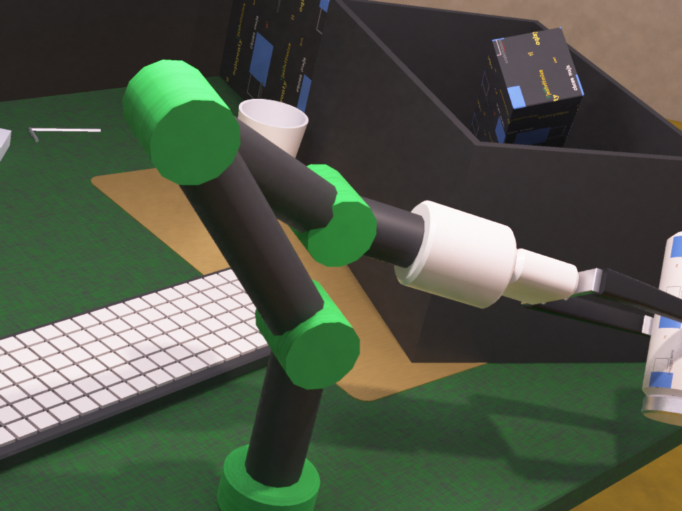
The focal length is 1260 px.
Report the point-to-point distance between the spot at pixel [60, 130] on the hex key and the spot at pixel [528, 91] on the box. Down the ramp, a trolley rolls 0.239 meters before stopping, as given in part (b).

0.562 meters

